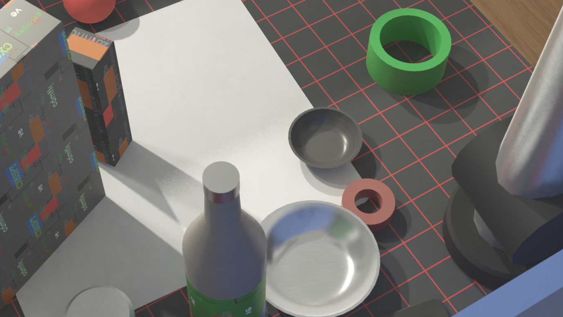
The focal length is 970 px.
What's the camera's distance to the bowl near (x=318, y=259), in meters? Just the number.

1.068

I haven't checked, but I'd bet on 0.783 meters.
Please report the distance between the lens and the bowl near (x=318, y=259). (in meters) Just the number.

1.068

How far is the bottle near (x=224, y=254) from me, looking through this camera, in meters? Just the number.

0.833

